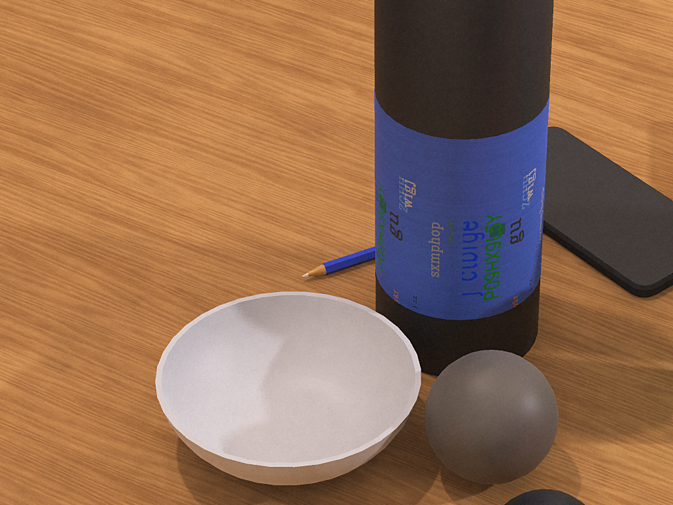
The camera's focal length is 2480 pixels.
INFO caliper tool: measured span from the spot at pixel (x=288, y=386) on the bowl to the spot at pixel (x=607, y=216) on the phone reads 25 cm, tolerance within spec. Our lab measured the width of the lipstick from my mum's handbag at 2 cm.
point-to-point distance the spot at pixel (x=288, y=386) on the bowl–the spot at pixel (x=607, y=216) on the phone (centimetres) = 25
